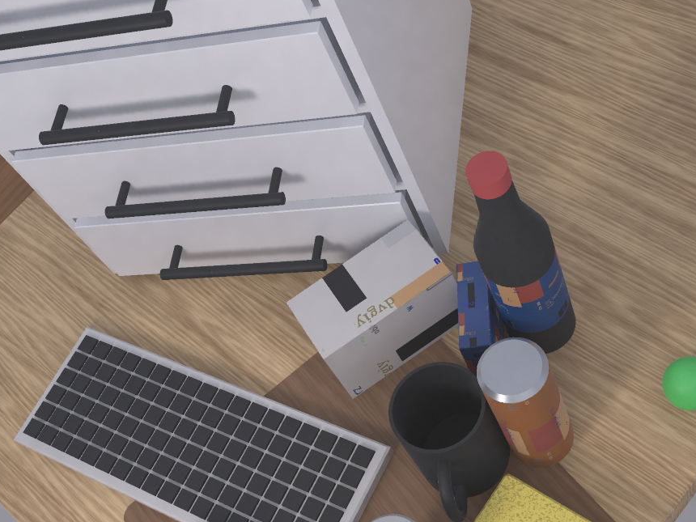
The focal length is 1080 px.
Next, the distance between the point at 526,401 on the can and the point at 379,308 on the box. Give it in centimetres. 18.1 centimetres.
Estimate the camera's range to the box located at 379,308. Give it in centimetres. 90.8 centimetres.
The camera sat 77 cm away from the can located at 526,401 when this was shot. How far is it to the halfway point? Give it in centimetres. 38.5 centimetres.
